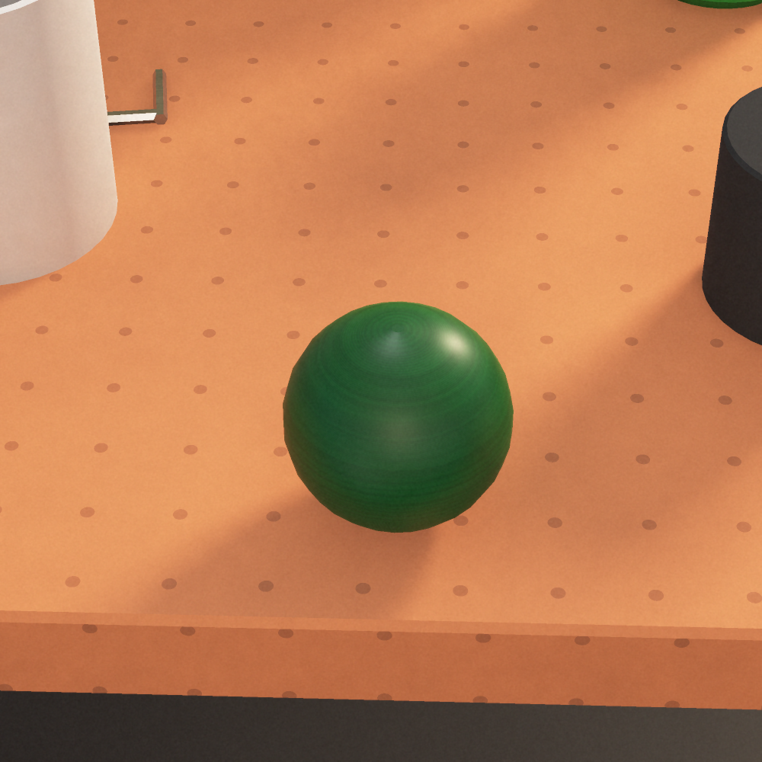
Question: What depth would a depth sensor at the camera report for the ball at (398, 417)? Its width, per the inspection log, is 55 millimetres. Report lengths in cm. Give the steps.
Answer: Physical size = 5.5 cm (given)
Edge pixels: (283, 417), (513, 417)
Size in pixels = 513 - 283 = 230 px
Focal length ~ 1900 px
Distance = focal length * physical size / size in pixels = 1900 * 5.5 / 230 = 45.4 cm
